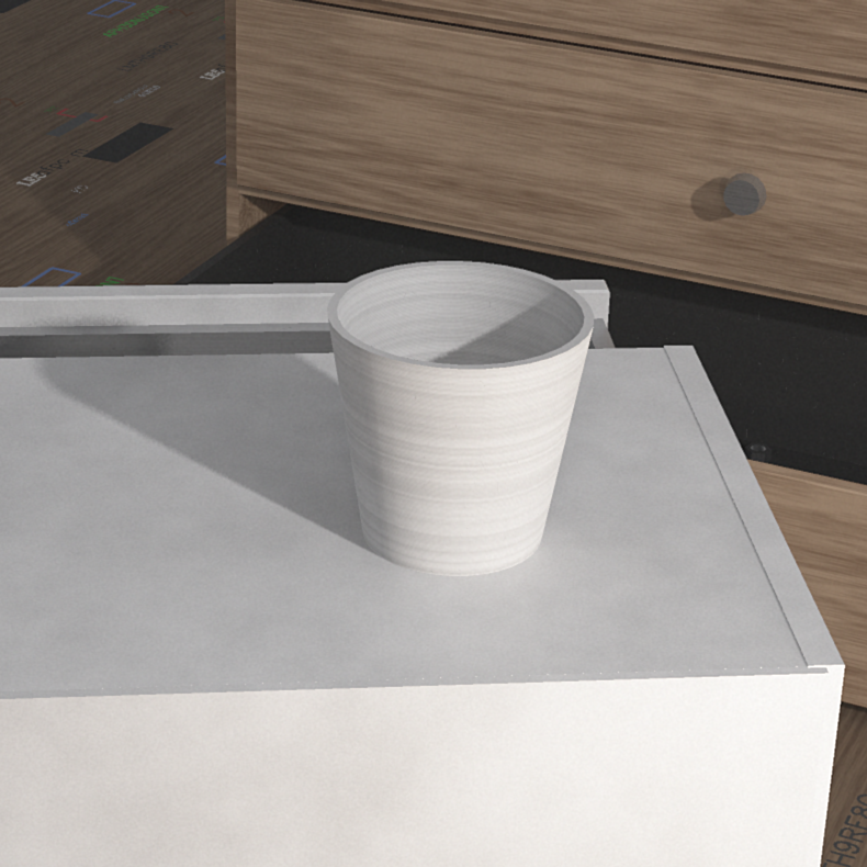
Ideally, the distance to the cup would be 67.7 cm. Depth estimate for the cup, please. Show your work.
Real size ≈ 10.1 cm
Endpoints: (460, 261), (460, 575)
Apparent size = 575 − 261 = 314 px
Focal length ≈ 2460 px
Distance = focal length × real size / apparent size = 2460 × 10.1 / 314 = 79.1 cm
